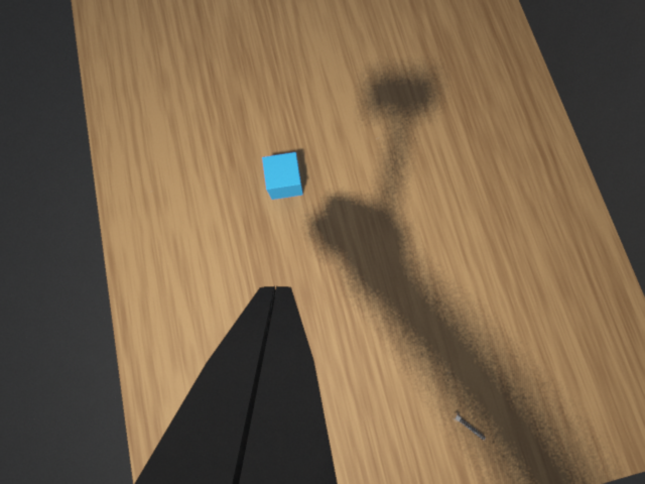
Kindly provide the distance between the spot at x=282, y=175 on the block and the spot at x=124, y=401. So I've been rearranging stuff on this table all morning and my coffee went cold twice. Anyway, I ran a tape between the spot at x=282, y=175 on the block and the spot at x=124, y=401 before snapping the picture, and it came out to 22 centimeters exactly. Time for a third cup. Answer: 22 centimeters
